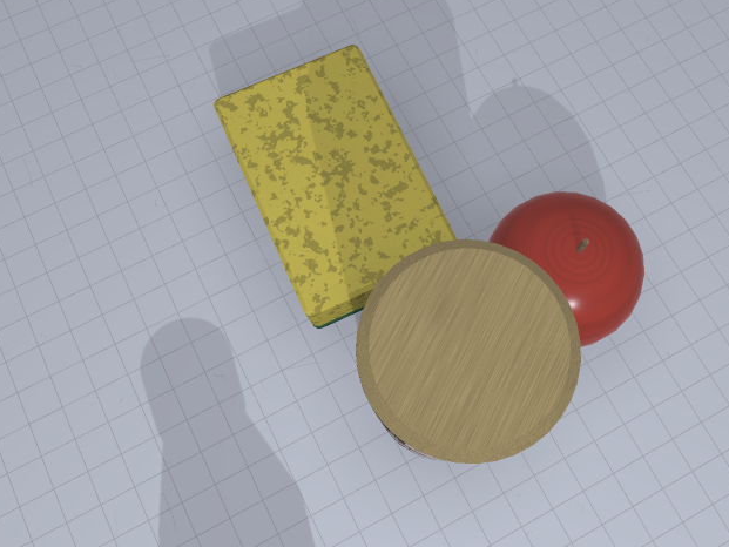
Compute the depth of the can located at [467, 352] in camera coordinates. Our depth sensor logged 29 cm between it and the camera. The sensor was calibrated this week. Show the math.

Distance from the camera = 29.0 cm, as given
There's nothing to calculate: the depth is 29.0 cm.
